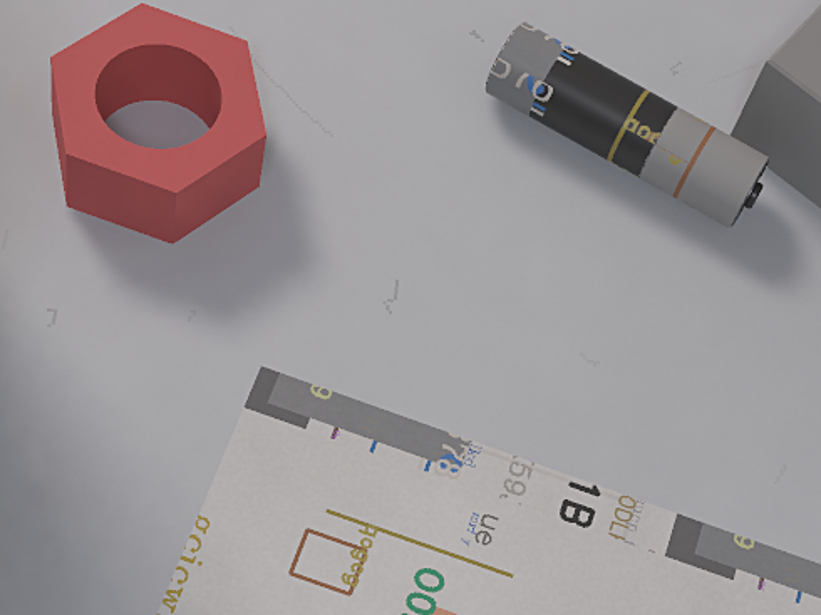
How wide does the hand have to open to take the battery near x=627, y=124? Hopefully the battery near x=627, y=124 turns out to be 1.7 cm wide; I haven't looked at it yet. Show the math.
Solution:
Distance from the camera ~ 37.5 cm
Opposite edges: (609, 159), (647, 90)
Span in pixels = sqrt((647 - 609)**2 + (159 - 90)**2) = 79 px
Focal length ~ 2160 px
Actual span = distance from the camera * span in pixels / focal length = 37.5 * 79 / 2160 = 1.4 cm
